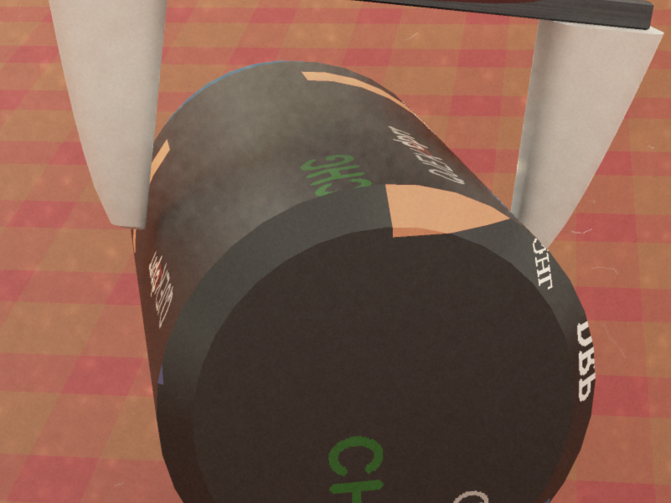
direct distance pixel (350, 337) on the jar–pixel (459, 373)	0.02m
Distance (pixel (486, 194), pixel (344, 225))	0.04m
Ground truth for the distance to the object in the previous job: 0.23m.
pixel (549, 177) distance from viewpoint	0.33m
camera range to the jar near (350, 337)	0.27m
